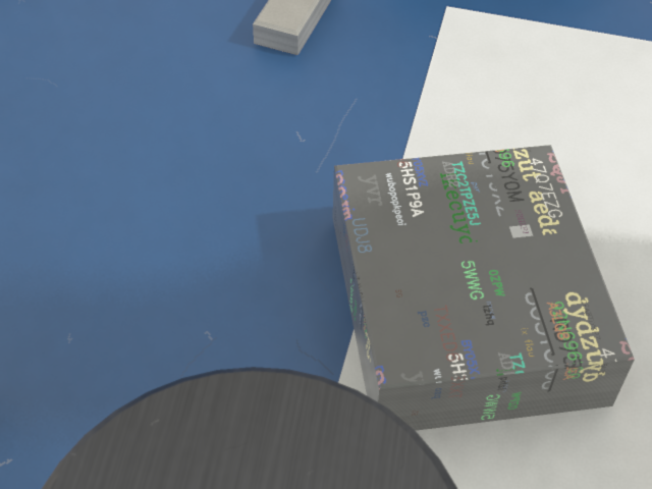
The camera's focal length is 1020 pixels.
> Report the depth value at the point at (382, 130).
377 millimetres.
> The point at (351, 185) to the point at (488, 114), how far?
86 millimetres.
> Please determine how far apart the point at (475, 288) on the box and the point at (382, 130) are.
99 millimetres.
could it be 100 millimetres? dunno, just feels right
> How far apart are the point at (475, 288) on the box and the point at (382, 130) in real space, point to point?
99 millimetres.
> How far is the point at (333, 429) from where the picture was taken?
155 millimetres.
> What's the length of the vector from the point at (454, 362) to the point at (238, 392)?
132 millimetres.
